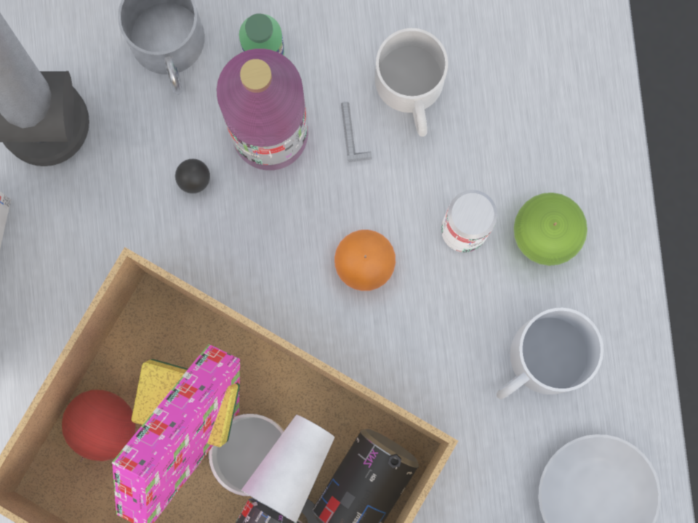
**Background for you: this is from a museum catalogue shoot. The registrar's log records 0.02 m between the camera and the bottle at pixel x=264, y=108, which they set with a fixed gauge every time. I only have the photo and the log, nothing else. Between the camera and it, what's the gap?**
That 0.02 m doesn't fit this picture. I'd estimate 1.7 m.

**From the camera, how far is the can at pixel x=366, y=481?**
around 1.84 m

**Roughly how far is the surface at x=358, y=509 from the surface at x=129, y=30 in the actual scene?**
around 0.6 m

